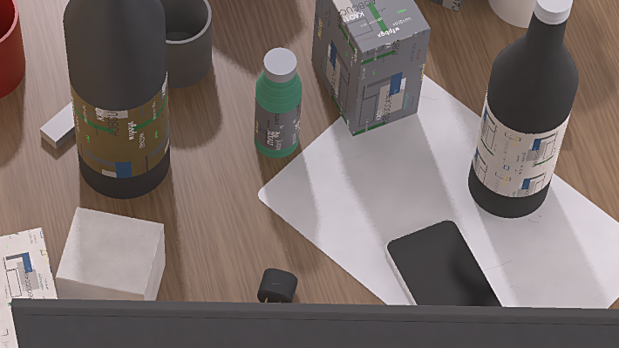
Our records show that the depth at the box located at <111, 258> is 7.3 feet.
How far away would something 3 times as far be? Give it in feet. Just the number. 21.9
